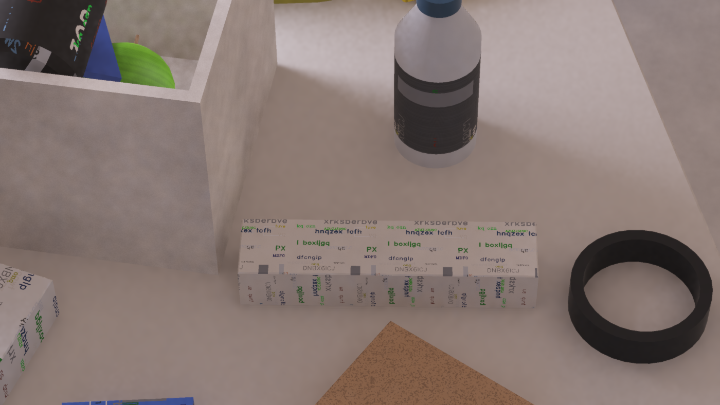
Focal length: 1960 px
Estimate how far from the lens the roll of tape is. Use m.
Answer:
Approx. 1.3 meters.
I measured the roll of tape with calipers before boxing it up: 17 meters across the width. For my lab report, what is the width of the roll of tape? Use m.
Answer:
Roughly 0.1 meters. The 17 meters figure must have the wrong number or unit.
